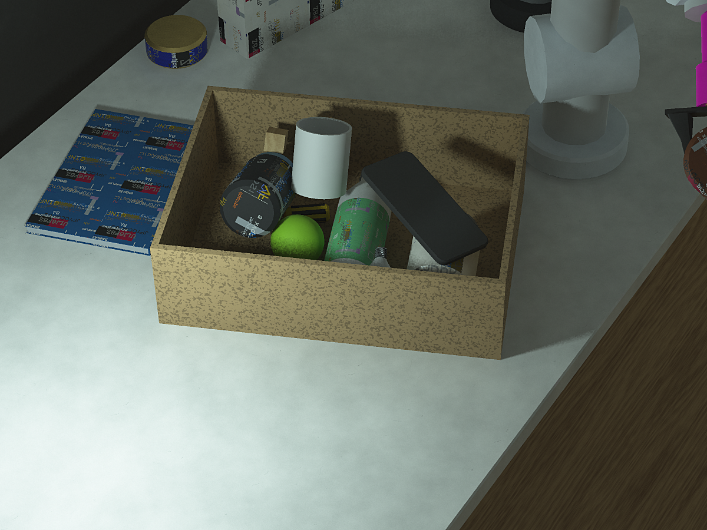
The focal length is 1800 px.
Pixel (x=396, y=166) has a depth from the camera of 7ft.
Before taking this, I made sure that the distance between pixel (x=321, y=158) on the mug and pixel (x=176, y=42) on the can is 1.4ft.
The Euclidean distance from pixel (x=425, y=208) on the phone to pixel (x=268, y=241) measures 0.7ft.
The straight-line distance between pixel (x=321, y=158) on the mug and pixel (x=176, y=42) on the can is 1.4ft.
